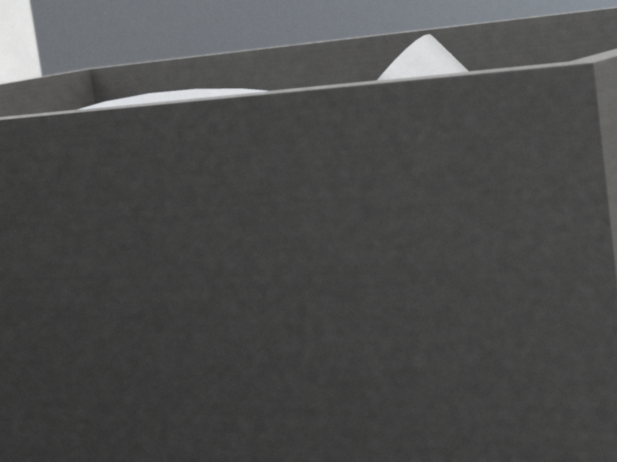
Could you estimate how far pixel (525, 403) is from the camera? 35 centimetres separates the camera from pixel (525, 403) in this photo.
35 centimetres

